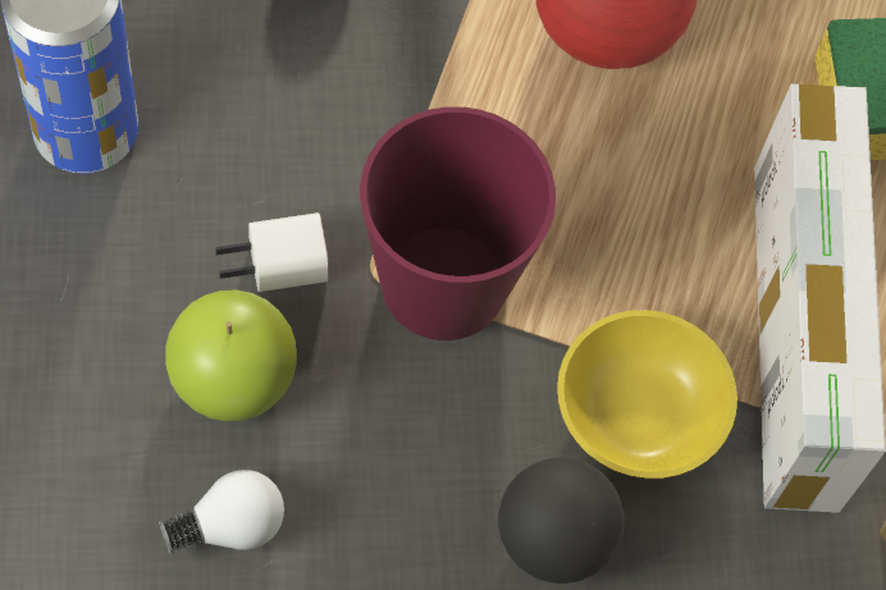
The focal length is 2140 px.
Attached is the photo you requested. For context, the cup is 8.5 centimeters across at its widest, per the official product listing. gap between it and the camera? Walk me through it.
Physical span ≈ 8.5 cm (your figure)
Opposite edges: (371, 242), (555, 197)
Span in the image = √((555 - 371)² + (242 - 197)²) = 189 px
Distance = focal length · physical span / span in the image = 2140 · 8.5 / 189 = 96.2 cm
